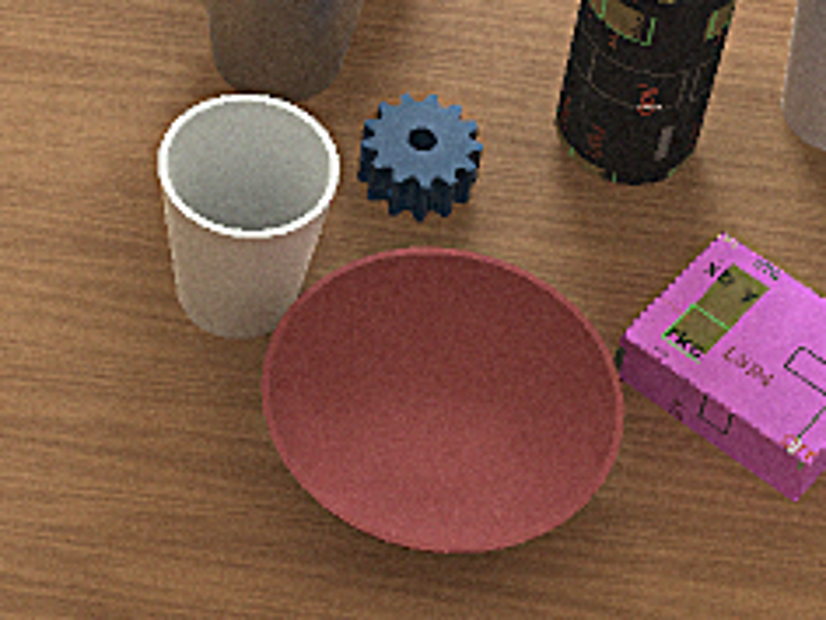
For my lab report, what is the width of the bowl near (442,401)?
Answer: 13.8 cm
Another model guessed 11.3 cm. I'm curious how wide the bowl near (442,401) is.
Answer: 13.8 cm
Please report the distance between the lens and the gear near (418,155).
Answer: 123.8 cm
